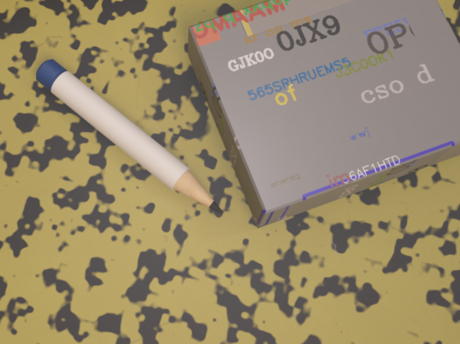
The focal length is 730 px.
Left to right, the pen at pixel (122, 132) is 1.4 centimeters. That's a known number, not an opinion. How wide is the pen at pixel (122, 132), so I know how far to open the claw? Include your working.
Actual size ≈ 1.4 cm, as given
Answer: 1.4 cm
